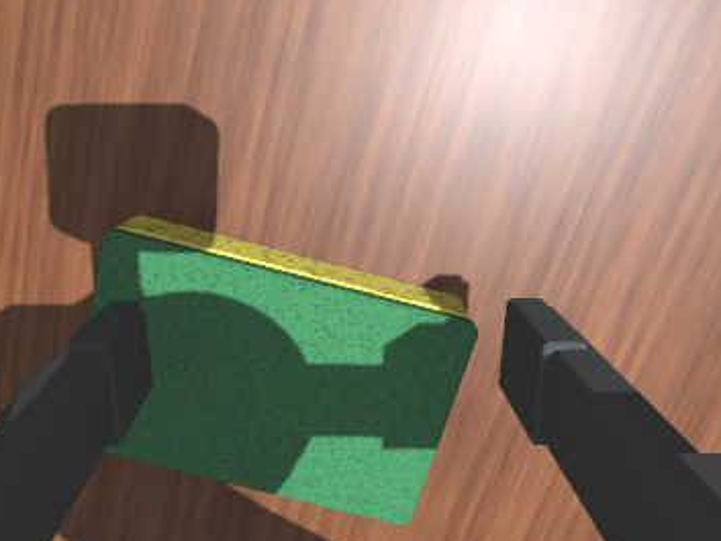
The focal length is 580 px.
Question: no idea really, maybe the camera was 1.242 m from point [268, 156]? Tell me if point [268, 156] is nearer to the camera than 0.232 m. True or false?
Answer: true

